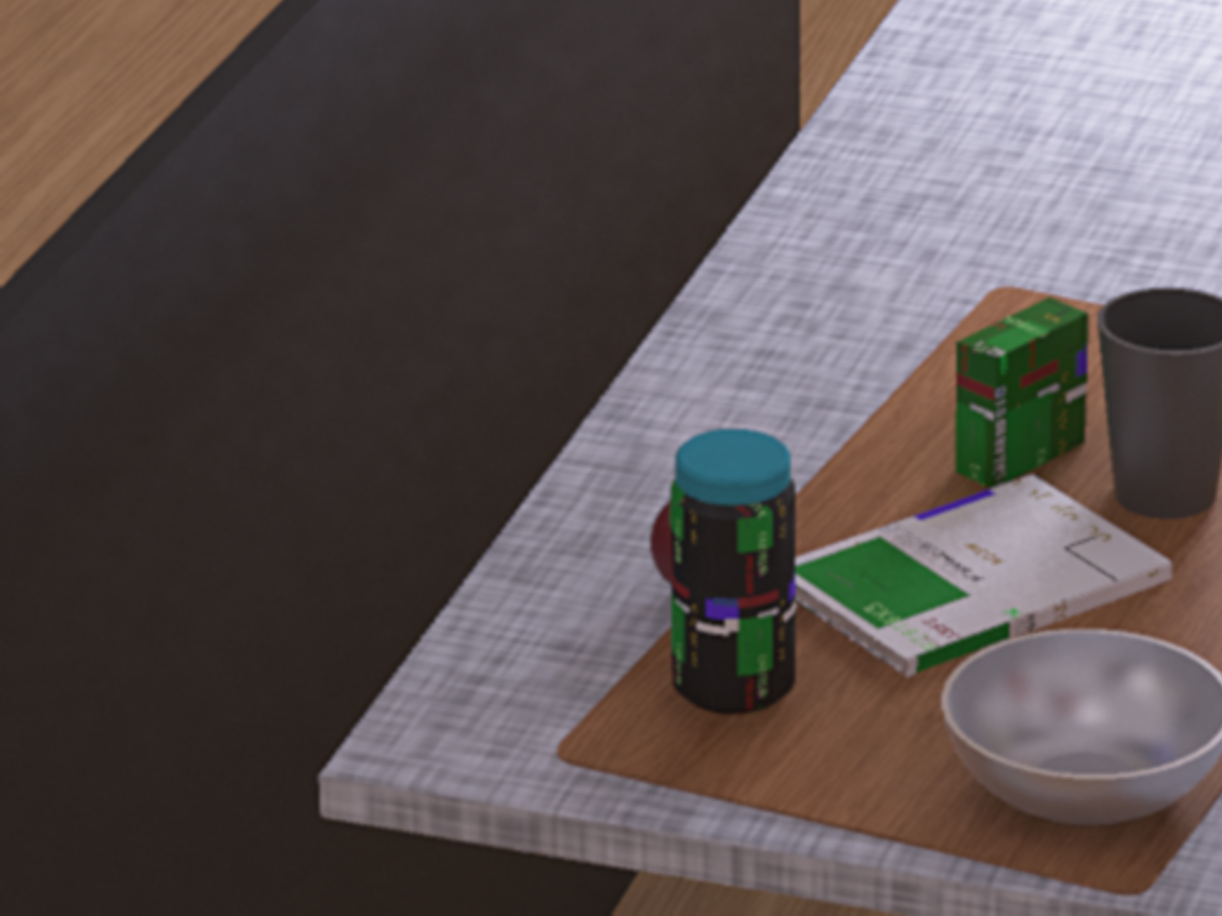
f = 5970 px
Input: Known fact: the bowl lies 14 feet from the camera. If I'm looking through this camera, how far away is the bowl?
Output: The camera is 14 feet from the bowl.
